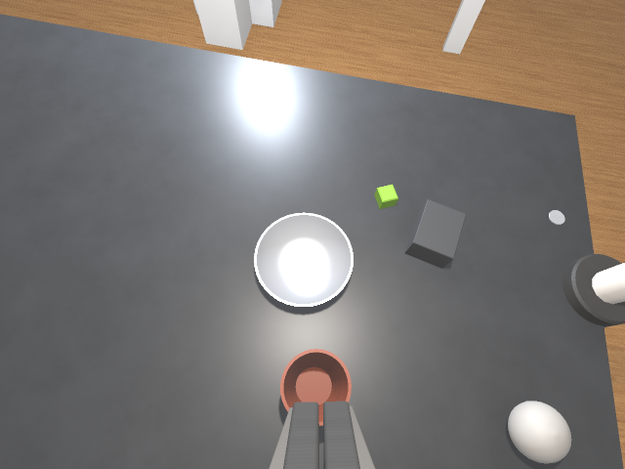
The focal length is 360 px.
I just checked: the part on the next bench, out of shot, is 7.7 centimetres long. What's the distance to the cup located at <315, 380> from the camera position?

40.1 centimetres.

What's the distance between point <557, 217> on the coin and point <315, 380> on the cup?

39.5 centimetres.

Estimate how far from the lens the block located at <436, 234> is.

43.5 centimetres.

